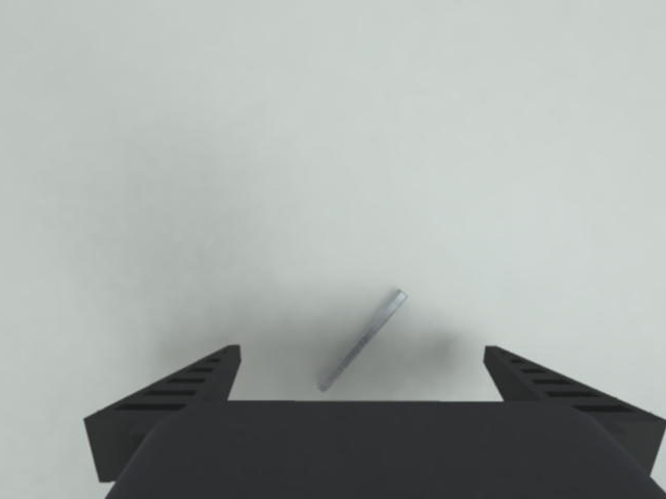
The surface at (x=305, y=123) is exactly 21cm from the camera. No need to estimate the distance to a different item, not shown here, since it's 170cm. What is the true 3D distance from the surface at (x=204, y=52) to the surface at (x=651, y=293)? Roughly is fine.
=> 31cm
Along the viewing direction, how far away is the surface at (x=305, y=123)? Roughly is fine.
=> 21cm
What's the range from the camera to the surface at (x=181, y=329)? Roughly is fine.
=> 22cm
